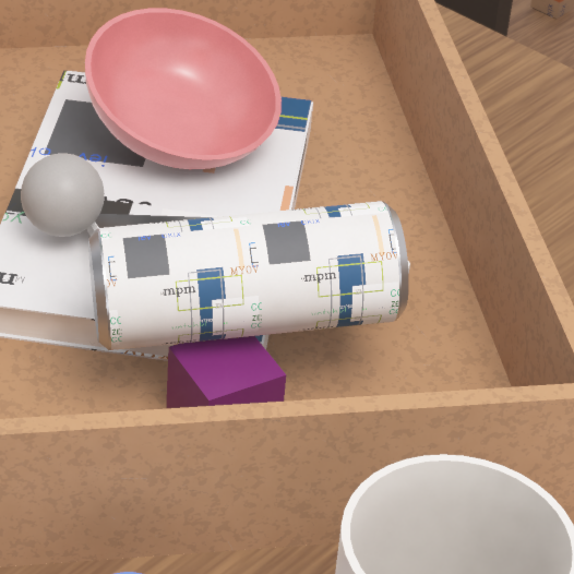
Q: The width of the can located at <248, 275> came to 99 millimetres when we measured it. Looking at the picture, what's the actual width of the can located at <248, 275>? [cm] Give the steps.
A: True size = 9.9 cm (as stated)
Answer: 9.9 cm
